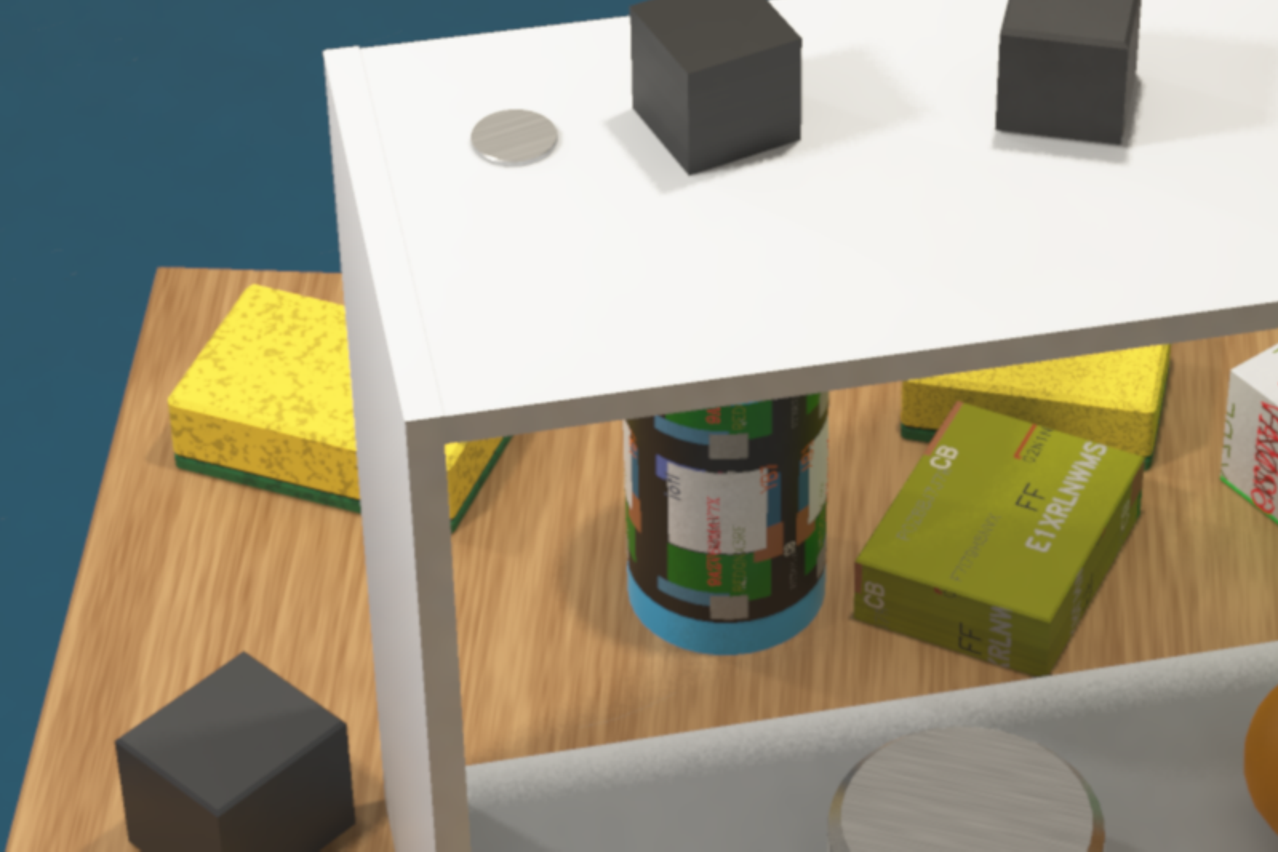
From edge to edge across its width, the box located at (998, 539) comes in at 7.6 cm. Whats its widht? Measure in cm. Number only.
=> 7.6
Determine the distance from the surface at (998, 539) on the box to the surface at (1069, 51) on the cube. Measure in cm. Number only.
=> 32.7
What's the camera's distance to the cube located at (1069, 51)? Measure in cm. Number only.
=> 108.5
